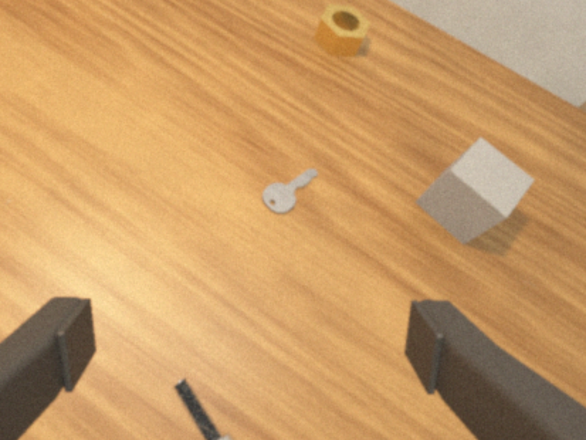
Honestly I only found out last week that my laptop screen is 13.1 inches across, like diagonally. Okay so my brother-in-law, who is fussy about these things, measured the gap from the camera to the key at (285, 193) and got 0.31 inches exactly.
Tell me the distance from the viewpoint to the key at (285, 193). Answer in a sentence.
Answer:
That 0.31 inches doesn't fit this picture. I'd estimate 10.6 inches.
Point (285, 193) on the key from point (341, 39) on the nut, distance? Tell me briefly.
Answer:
About 5.9 inches.
